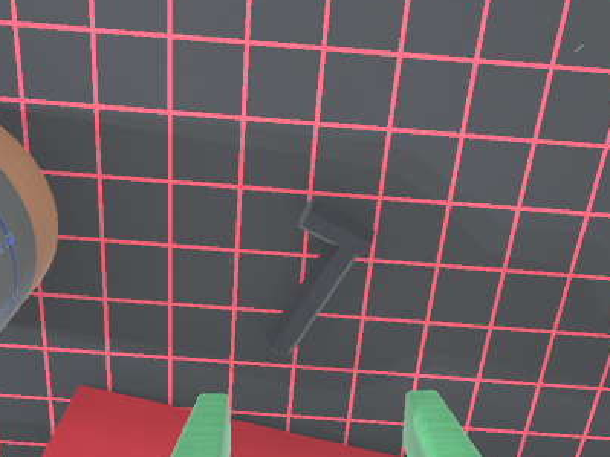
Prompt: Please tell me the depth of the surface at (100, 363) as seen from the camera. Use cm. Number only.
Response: 18

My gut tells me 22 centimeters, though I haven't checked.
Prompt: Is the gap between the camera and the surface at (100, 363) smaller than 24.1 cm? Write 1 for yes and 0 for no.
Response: 1

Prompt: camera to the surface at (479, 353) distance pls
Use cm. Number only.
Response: 18

